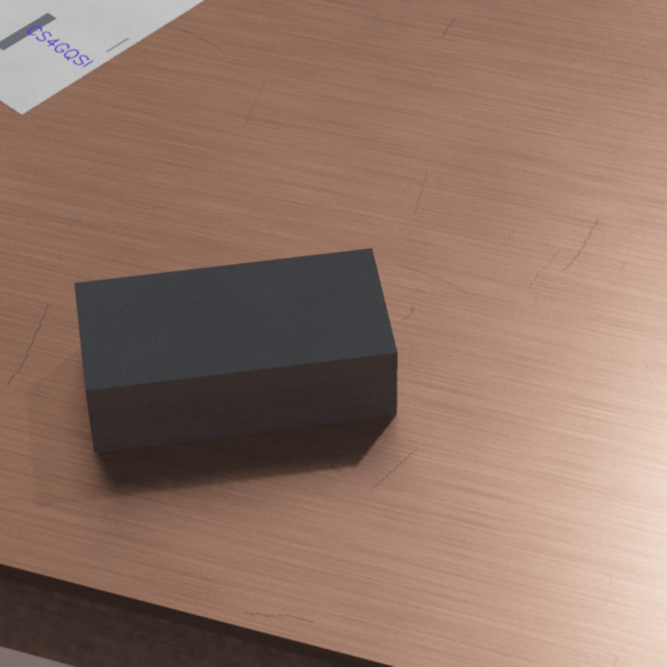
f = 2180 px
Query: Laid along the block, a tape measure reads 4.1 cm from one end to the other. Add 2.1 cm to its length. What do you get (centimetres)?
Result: 6.2 cm
